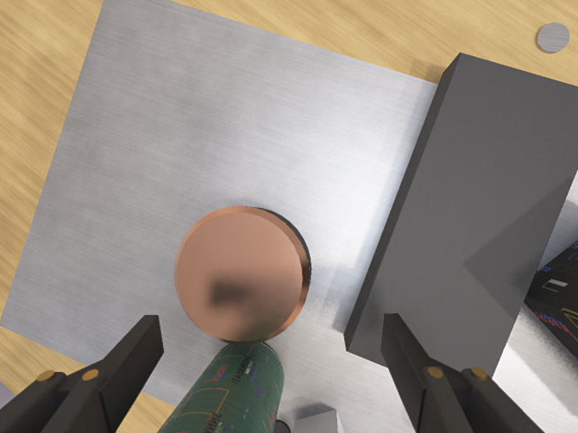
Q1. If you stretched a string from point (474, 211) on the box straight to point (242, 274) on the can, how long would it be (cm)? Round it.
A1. 14 centimeters.

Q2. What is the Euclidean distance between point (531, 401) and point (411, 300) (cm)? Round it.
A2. 11 centimeters.

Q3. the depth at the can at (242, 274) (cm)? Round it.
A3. 17 centimeters.

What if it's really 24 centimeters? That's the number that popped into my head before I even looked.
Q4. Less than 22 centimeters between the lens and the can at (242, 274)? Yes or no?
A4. Yes.

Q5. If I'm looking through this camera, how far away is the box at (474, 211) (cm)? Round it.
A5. 16 centimeters.

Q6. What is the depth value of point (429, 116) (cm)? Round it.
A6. 18 centimeters.

